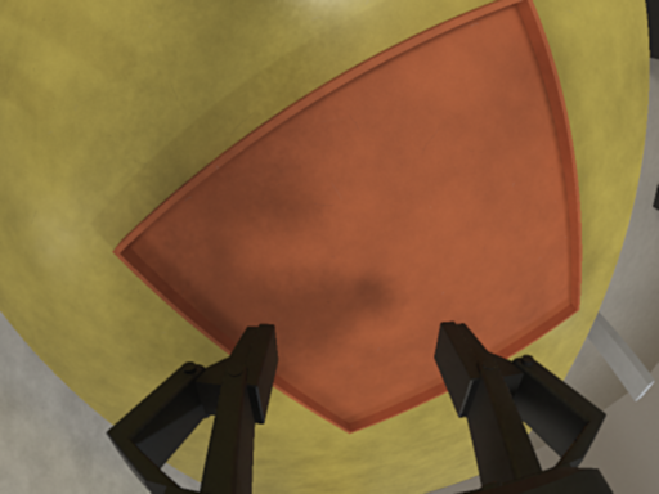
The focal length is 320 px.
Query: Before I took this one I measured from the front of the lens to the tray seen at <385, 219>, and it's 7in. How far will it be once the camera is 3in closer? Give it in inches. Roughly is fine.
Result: 4in
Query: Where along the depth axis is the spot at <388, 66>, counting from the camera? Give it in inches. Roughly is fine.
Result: 5in
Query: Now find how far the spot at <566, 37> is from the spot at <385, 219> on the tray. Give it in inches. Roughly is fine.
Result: 7in
